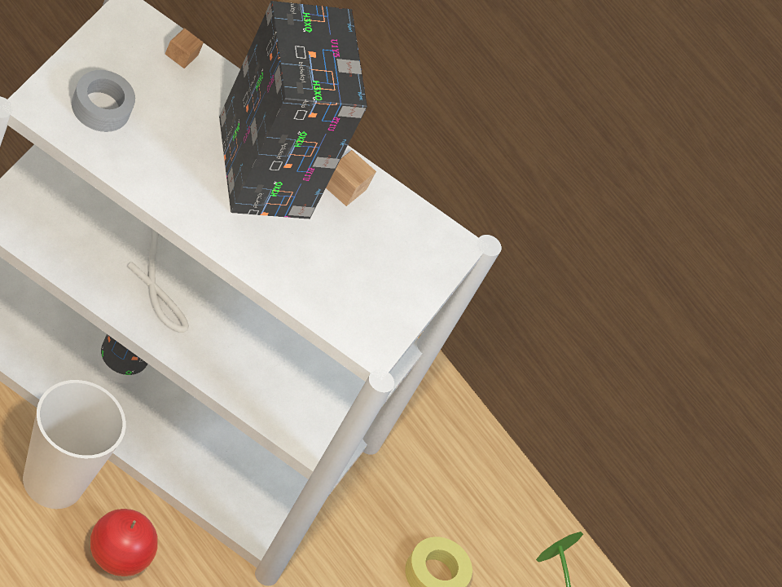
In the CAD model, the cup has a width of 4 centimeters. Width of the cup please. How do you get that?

Actual size ≈ 4.0 cm (from the question)
No estimate is needed, so the answer is 4.0 cm.
